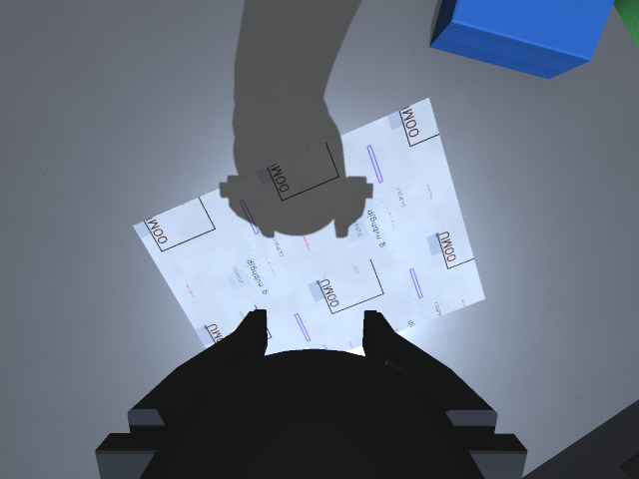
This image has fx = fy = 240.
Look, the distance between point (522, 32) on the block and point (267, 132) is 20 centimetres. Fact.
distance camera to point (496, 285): 25 centimetres
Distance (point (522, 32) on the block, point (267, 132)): 20 centimetres
